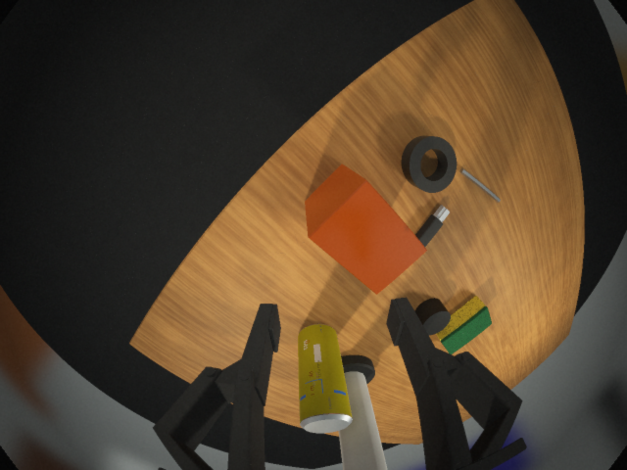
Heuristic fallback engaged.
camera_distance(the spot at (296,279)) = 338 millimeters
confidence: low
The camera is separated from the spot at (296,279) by 261 millimeters.
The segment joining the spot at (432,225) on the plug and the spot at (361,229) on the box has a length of 129 millimeters.
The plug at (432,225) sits 231 millimeters from the camera.
